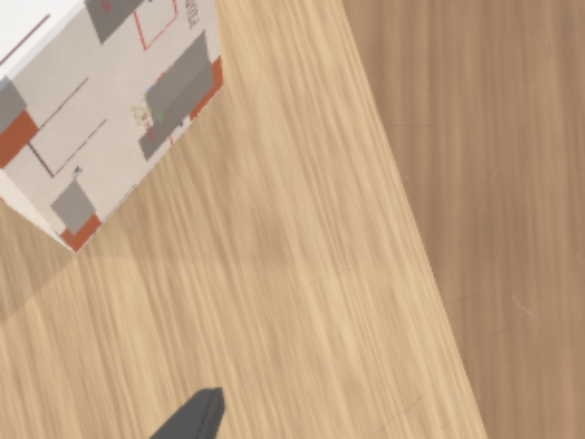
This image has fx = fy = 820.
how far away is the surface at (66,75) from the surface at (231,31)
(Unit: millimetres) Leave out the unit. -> 83
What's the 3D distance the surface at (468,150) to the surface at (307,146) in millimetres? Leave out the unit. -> 43
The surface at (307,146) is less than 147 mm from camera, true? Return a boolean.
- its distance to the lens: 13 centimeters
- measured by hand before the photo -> True
